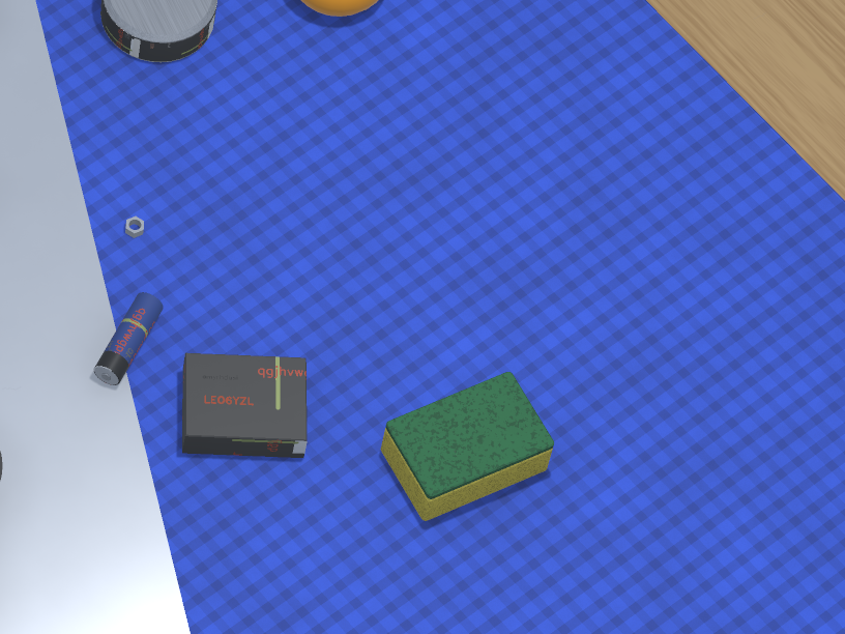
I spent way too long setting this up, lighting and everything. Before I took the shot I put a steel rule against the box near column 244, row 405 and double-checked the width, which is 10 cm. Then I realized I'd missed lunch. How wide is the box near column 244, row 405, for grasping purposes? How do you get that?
Real size = 10.0 cm (given)
No estimate is needed, so the answer is 10.0 cm.
